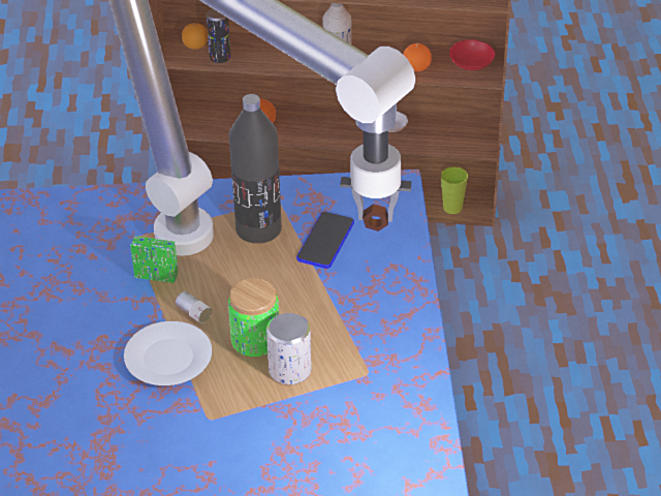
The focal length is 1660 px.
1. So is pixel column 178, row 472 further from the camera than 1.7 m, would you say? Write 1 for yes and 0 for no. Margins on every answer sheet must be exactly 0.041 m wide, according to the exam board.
1.
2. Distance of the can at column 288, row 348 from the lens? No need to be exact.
~2.8 m.
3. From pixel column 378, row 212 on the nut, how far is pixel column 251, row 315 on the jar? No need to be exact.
~0.3 m.
